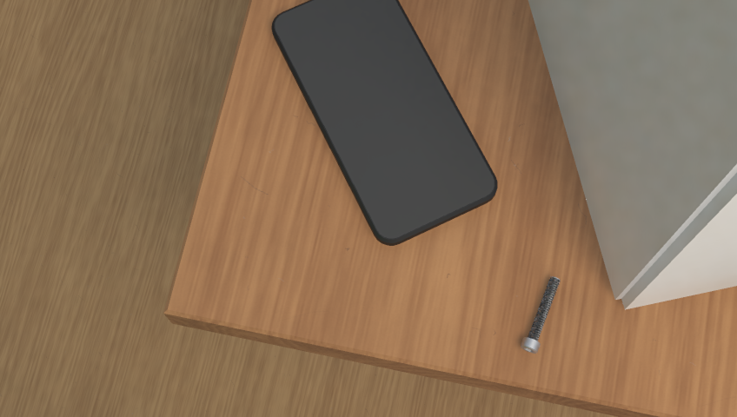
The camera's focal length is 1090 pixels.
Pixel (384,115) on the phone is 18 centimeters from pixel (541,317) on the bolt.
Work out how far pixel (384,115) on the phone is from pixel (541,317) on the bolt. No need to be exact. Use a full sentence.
In the real scene, pixel (384,115) on the phone and pixel (541,317) on the bolt are separated by 18 centimeters, point to point.
